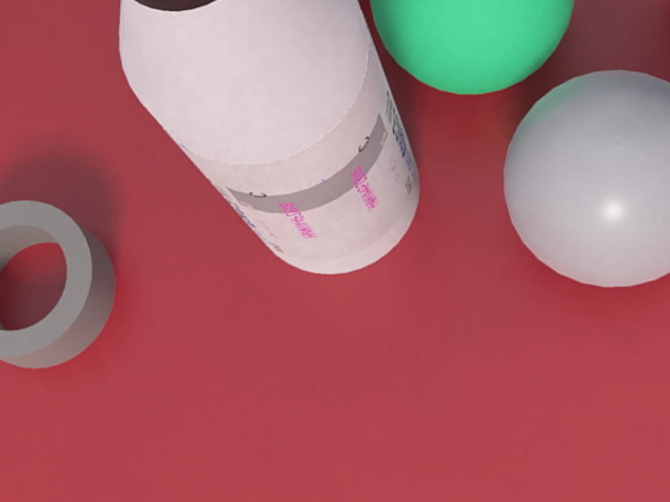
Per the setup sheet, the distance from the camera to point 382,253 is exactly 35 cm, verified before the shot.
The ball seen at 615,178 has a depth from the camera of 28.9 cm.
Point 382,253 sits 35 cm from the camera.
